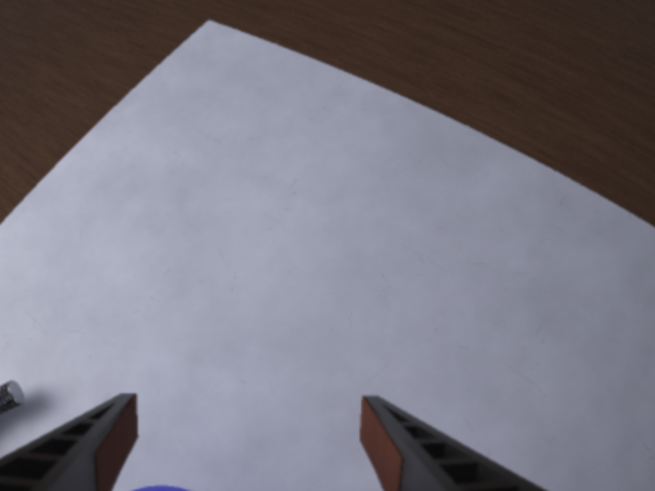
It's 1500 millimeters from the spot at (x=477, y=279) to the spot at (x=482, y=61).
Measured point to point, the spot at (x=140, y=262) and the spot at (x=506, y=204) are 287 millimeters apart.
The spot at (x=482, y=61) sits 1730 millimeters from the camera.
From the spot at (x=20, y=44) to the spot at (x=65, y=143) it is 768 millimeters.
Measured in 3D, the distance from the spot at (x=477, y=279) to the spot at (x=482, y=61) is 1500 millimeters.
